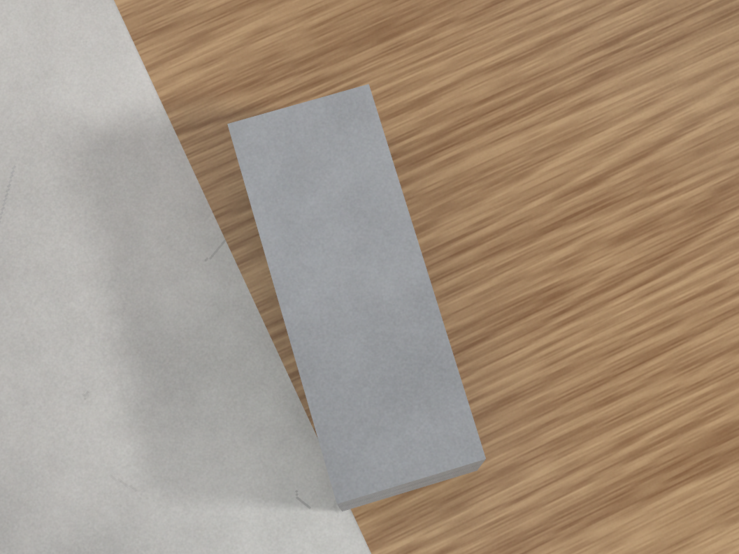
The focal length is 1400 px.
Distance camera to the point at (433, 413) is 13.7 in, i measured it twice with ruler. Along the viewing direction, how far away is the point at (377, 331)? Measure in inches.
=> Depth: 13.9 in.
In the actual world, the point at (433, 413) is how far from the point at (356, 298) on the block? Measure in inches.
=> 1.4 in
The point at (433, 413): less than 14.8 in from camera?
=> yes
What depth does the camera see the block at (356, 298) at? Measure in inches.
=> The depth is 14 in.
